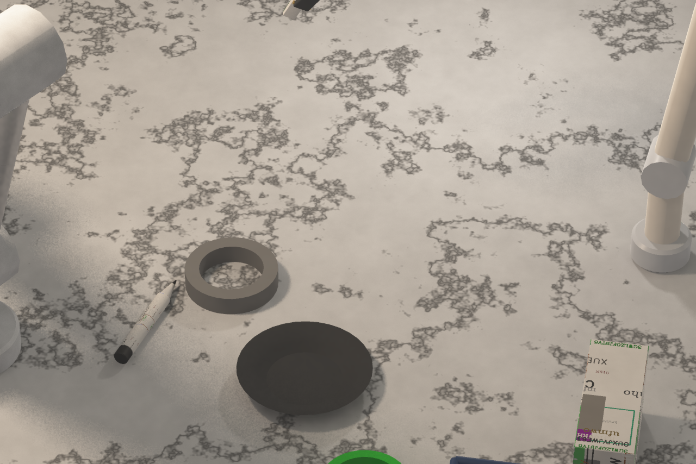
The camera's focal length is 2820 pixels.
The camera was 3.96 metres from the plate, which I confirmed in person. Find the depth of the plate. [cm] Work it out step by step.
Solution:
Distance from the camera = 396.0 cm (given)
There's nothing to calculate: the depth is 396.0 cm.
